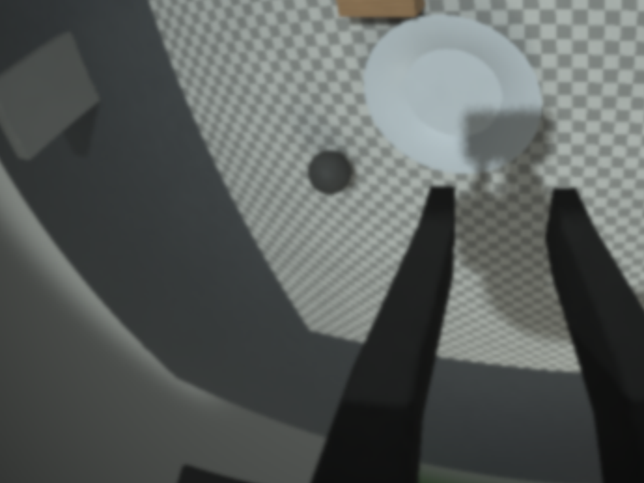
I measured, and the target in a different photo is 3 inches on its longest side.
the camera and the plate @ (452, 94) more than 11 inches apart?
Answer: yes
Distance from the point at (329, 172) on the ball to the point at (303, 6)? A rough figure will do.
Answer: 6 inches
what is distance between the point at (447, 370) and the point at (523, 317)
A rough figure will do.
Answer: 78 inches
